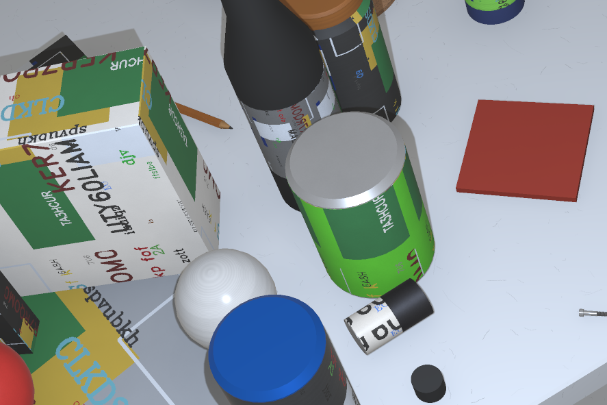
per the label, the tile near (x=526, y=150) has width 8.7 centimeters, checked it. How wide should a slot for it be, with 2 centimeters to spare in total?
10.7 centimeters.

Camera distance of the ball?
87.6 centimeters.

